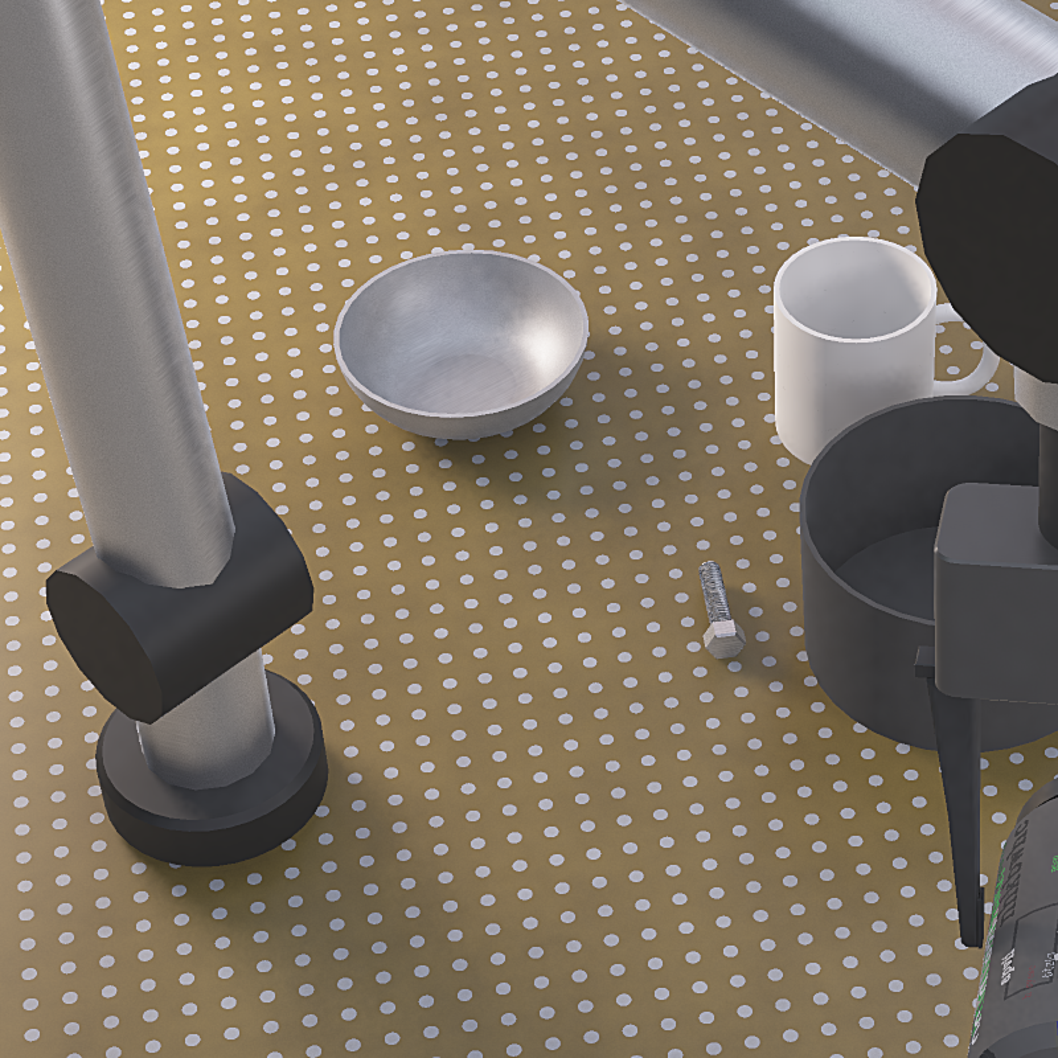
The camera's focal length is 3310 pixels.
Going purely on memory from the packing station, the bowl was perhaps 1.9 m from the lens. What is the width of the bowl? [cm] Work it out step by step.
Distance from the camera ≈ 186.7 cm
Edges: (333, 345), (586, 345)
Size in pixels = 586 − 333 = 253 px
Actual size = distance from the camera × size in pixels / focal length = 186.7 × 253 / 3310 = 14.3 cm
